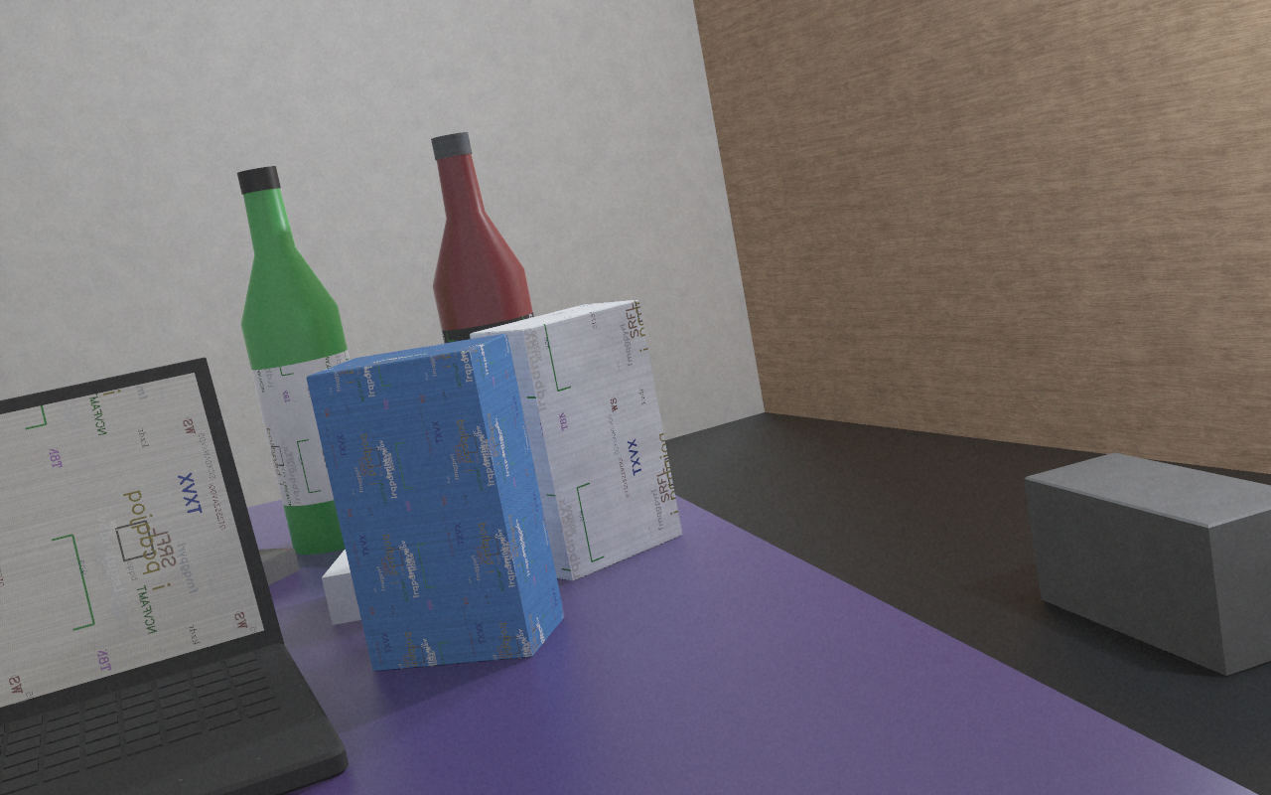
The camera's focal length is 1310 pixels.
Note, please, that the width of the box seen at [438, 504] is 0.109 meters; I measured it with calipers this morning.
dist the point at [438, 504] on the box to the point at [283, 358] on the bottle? 0.362 meters
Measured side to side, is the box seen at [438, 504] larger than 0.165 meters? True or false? False
